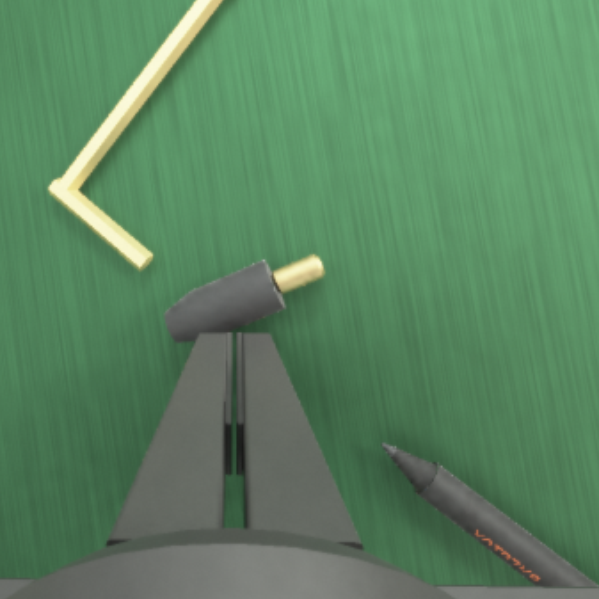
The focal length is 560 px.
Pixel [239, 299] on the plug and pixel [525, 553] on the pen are 7.5 cm apart.
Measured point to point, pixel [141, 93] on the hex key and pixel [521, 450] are 11.4 cm apart.
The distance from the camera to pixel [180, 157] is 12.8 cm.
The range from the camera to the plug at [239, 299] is 11.8 cm.
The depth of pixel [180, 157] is 12.8 cm.
